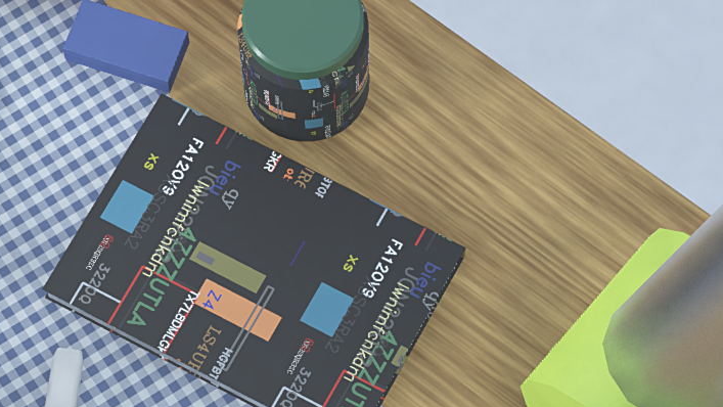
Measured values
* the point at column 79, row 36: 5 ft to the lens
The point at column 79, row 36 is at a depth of 5 ft.
